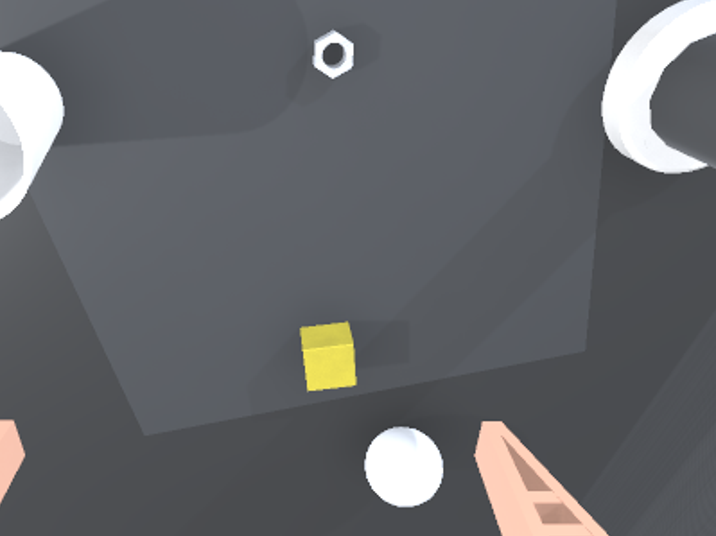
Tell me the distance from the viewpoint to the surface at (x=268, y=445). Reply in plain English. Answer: The distance from the camera to the surface at (x=268, y=445) is 42.6 cm.
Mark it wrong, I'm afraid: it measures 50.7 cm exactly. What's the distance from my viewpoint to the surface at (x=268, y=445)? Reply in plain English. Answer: The range from the camera to the surface at (x=268, y=445) is 50.7 cm.
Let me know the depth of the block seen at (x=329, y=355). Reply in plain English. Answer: The depth of the block seen at (x=329, y=355) is 42.8 cm.
